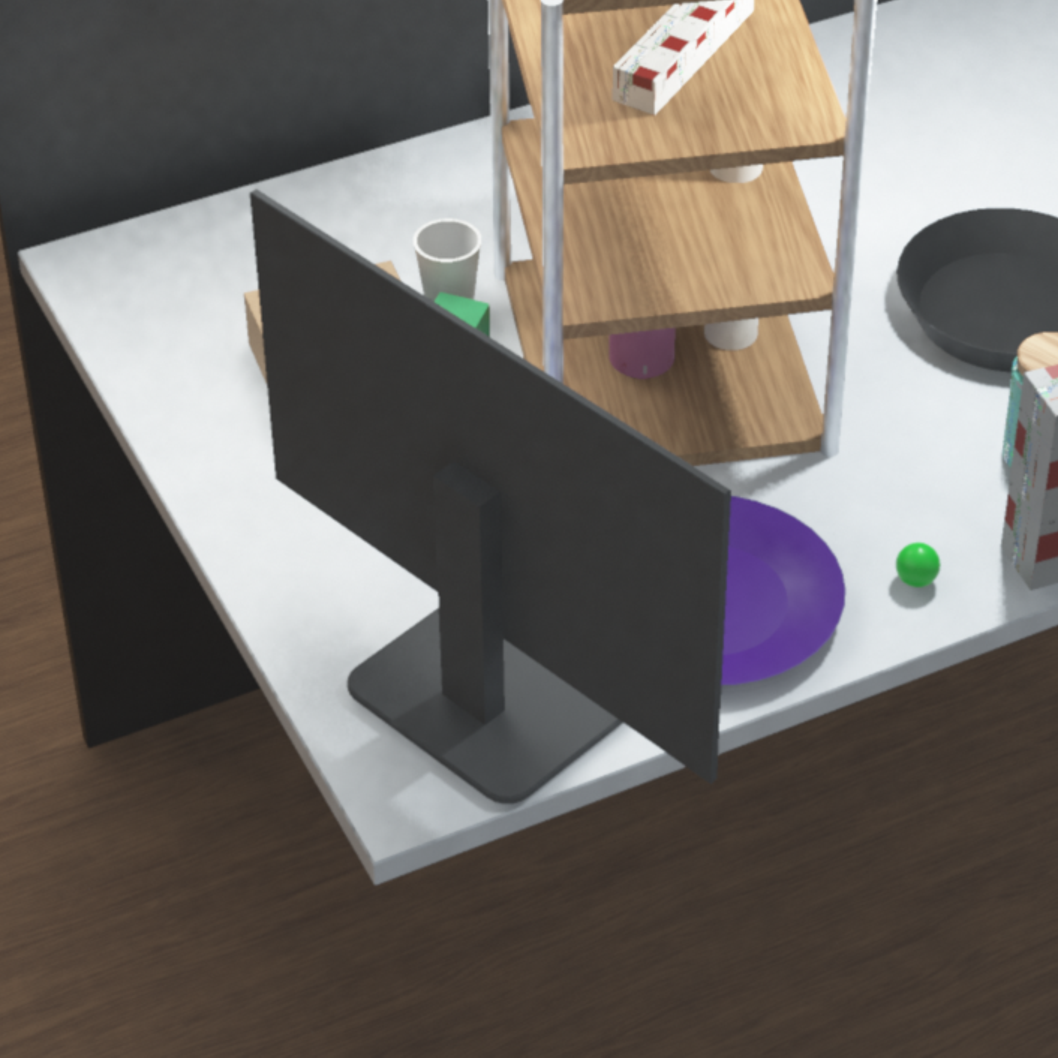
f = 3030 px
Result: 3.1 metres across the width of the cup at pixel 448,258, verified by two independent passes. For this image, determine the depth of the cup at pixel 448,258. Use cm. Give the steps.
3.1 metres can't be right, so I'll go by the picture.
Actual span ≈ 6.2 cm
Opposite edges: (417, 260), (478, 260)
Apparent span = 478 - 417 = 61 px
Distance from the camera = focal length × actual span / apparent span = 3030 × 6.2 / 61 = 308.0 cm
